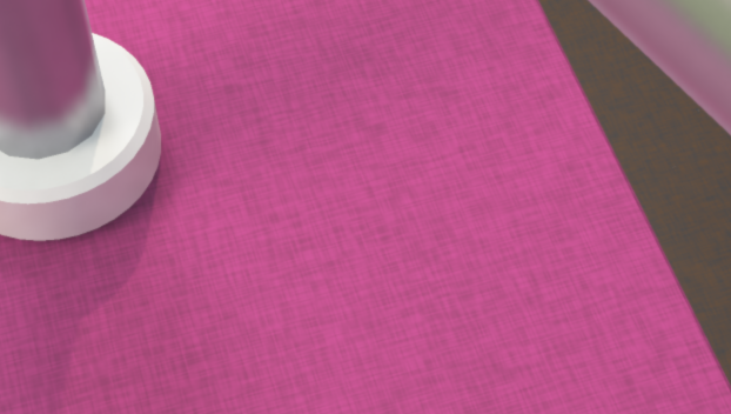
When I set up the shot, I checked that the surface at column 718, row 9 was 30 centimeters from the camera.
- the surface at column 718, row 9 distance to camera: 30 centimeters.
